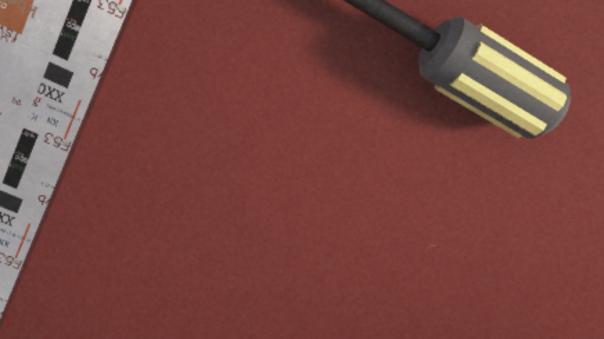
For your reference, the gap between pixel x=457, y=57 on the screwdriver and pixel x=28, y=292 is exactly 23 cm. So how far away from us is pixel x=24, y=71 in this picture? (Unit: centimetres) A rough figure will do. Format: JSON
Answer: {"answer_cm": 141}
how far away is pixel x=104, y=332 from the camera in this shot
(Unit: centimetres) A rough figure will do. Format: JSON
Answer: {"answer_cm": 32}
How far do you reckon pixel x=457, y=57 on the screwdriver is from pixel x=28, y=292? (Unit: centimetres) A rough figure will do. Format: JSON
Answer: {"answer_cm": 23}
